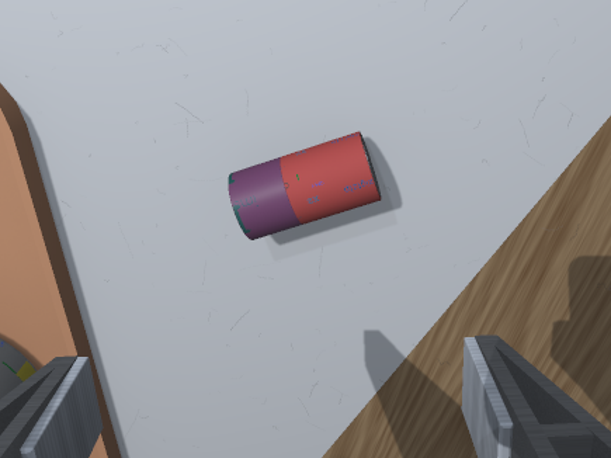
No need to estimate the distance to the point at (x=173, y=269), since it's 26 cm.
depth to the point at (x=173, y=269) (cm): 26
